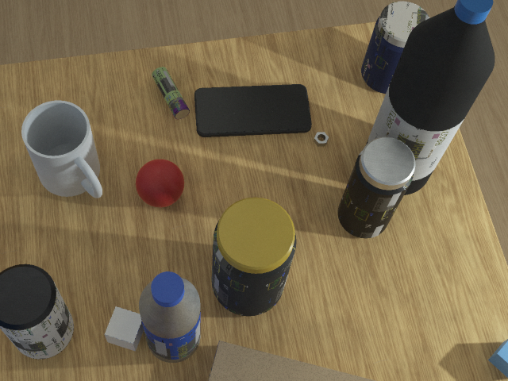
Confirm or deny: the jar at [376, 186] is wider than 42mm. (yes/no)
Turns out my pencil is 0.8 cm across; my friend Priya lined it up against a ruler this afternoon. Yes.
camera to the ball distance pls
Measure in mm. 865mm or so.
